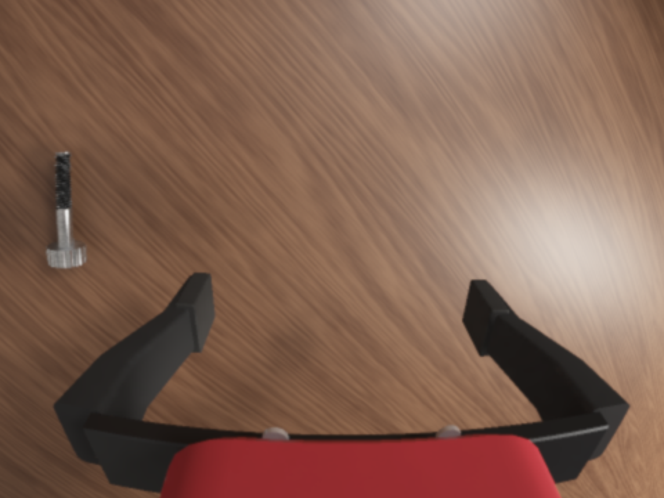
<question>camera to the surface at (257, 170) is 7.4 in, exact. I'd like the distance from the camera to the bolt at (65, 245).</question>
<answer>It's 6.3 in away.</answer>
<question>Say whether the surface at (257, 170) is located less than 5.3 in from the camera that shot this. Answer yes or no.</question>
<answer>No</answer>
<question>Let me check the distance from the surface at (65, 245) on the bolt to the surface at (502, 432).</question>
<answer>7 in</answer>
